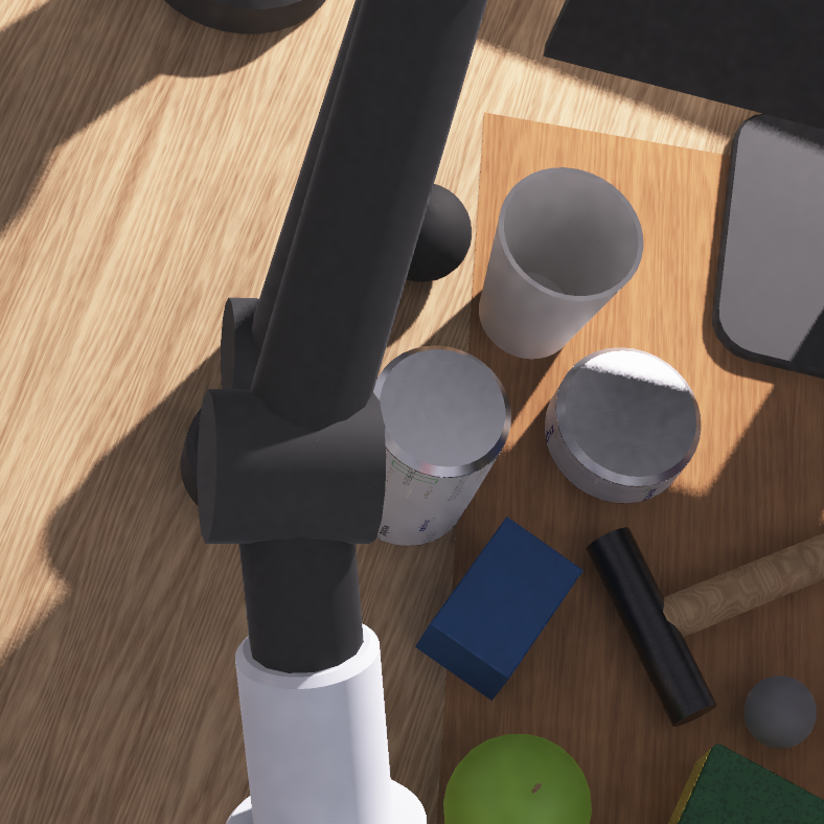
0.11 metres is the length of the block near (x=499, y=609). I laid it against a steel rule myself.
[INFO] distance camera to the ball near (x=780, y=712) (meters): 1.71
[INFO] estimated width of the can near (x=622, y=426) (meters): 0.11
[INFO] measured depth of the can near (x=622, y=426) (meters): 1.77
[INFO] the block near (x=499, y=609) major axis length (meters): 0.11
